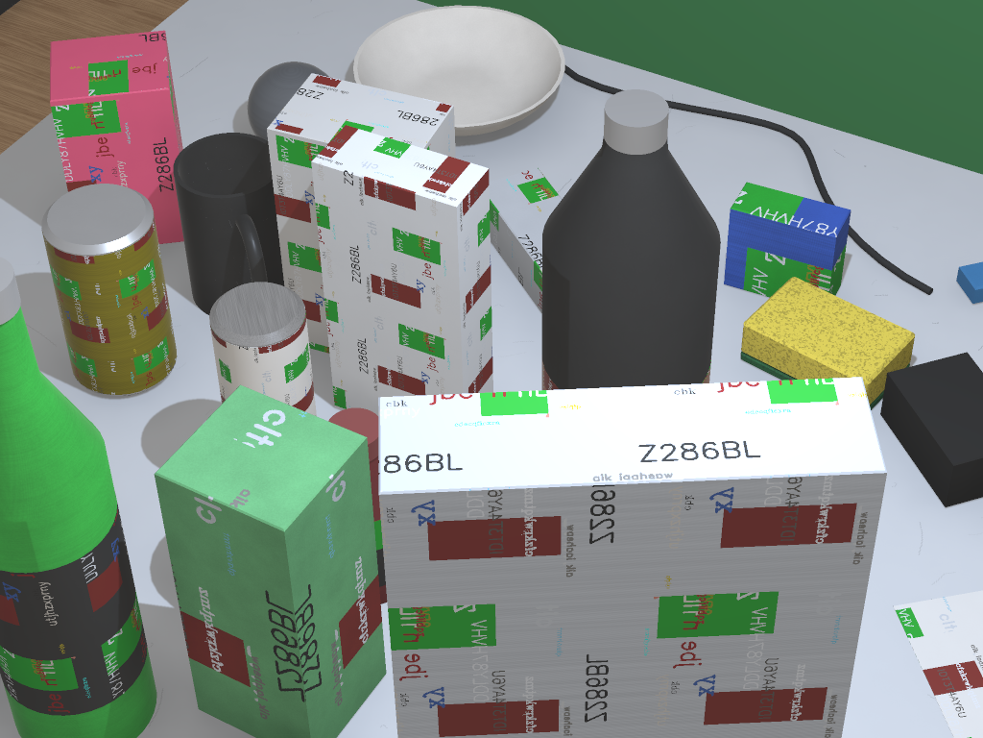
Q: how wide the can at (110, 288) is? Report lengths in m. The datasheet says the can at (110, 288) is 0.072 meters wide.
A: 0.072
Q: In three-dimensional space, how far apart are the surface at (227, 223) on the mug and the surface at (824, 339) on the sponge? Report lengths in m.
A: 0.415
